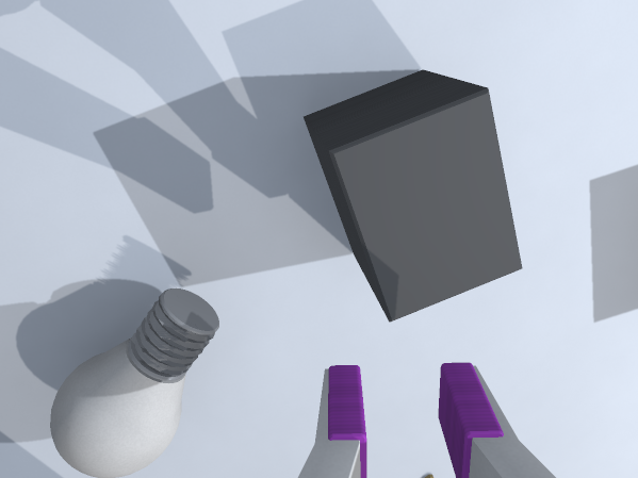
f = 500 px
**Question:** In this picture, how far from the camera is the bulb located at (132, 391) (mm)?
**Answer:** 182

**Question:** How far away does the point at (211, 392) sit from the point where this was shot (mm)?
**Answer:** 237

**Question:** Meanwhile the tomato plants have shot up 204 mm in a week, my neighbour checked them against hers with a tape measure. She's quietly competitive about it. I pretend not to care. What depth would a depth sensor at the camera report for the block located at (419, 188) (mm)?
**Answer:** 151

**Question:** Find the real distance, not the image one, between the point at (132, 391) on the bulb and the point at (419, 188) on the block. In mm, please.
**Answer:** 125

